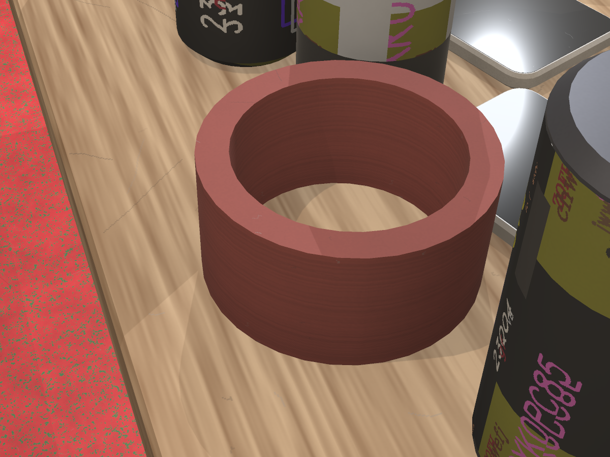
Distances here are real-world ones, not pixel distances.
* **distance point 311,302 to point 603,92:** 11.4 cm.
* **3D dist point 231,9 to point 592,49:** 15.9 cm.
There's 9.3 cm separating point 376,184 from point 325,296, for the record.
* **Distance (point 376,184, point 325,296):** 9.3 cm.
